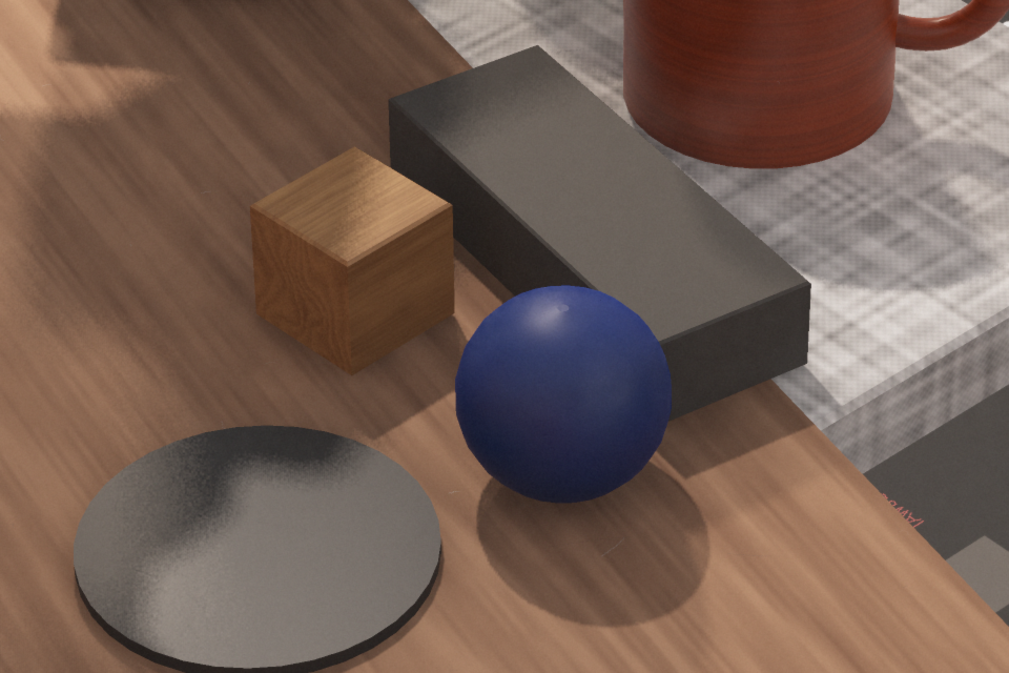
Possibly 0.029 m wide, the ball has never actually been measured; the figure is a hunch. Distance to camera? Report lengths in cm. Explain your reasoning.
Actual size ≈ 5.6 cm
Edge pixels: (455, 394), (671, 394)
Size in the image = 671 − 455 = 216 px
Focal length ≈ 3960 px
Distance = focal length × actual size ÷ size in the image = 3960 × 5.6 ÷ 216 = 102.7 cm
